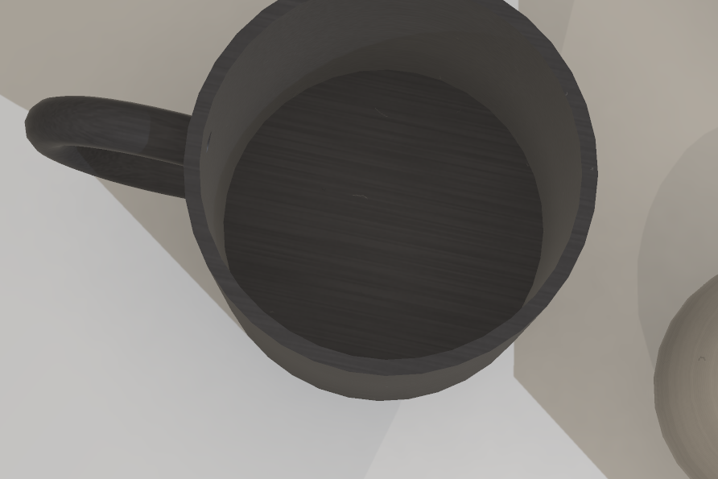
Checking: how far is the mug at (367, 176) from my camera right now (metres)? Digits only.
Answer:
0.469
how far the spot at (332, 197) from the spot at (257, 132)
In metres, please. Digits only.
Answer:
0.023
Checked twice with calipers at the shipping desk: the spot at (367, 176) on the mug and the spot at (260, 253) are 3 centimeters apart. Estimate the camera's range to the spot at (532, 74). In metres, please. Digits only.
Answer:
0.416
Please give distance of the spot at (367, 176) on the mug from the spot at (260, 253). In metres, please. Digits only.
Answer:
0.03
